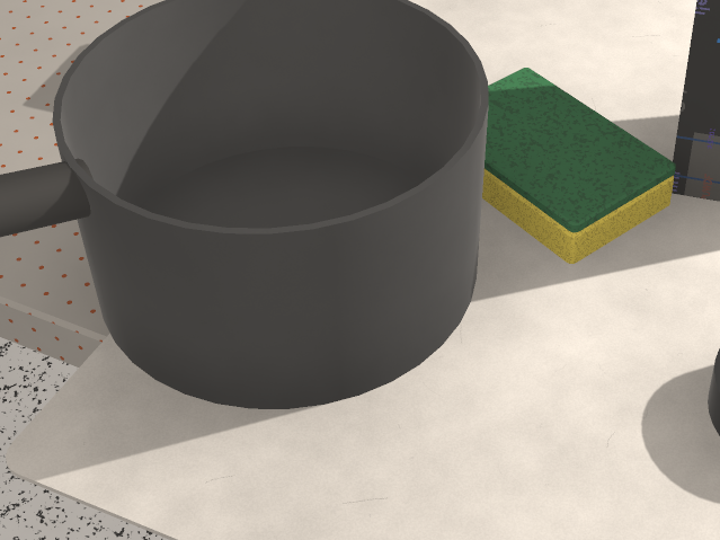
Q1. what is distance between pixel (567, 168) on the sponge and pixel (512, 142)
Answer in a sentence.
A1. A string stretched from pixel (567, 168) on the sponge to pixel (512, 142) would measure 3.1 cm.

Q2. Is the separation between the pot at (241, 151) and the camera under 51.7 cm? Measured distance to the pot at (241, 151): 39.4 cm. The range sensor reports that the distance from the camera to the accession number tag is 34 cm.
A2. yes

